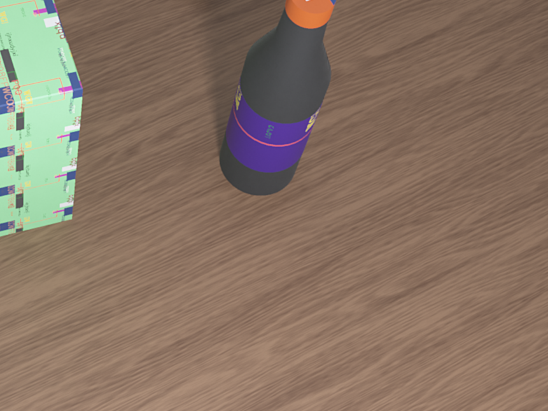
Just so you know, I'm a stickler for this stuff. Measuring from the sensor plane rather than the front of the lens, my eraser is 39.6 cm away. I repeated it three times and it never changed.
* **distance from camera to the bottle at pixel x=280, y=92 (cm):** 97.2
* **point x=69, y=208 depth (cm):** 105.1
